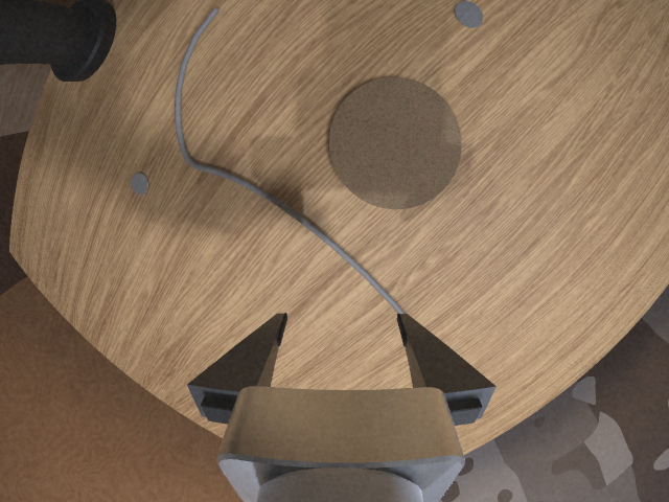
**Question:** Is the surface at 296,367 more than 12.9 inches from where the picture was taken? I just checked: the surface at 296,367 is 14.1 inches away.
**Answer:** yes

